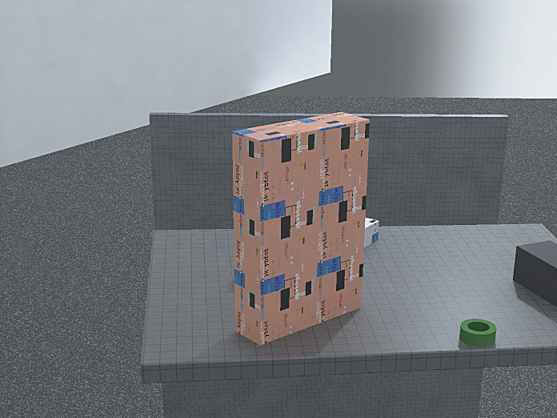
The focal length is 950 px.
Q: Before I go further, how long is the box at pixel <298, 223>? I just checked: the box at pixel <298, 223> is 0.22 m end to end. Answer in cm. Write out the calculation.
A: Physical size ≈ 22.0 cm (given)
No estimate is needed, so the answer is 22.0 cm.
